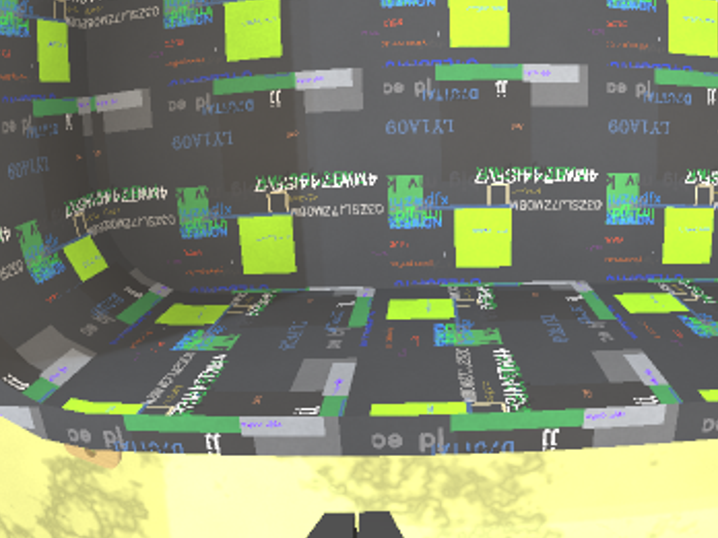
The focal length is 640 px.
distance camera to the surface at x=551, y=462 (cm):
17.3
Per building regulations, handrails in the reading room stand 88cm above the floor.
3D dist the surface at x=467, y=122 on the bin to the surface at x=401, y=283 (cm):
4.3
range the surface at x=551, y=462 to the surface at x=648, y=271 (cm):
6.2
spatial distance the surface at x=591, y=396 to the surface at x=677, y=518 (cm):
11.7
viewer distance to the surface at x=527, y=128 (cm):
14.8
